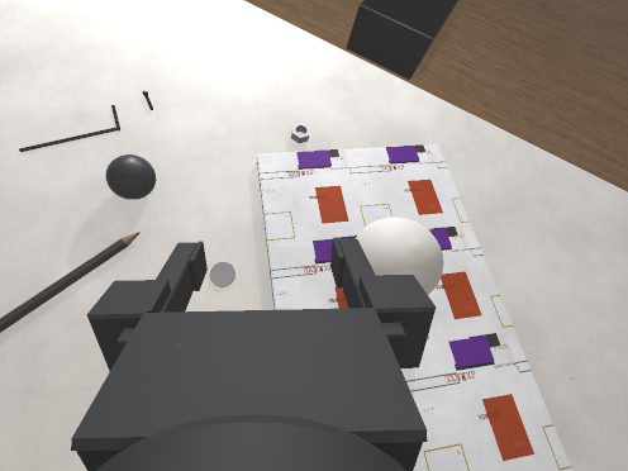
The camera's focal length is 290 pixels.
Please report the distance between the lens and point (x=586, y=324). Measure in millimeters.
Roughly 258 mm
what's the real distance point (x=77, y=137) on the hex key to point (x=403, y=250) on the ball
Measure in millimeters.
Roughly 273 mm
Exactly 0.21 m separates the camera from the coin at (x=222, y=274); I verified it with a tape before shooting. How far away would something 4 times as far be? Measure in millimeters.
840 mm
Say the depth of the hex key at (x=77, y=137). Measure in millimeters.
Roughly 222 mm
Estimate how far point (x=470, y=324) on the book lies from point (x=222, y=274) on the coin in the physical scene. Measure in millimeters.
Roughly 182 mm
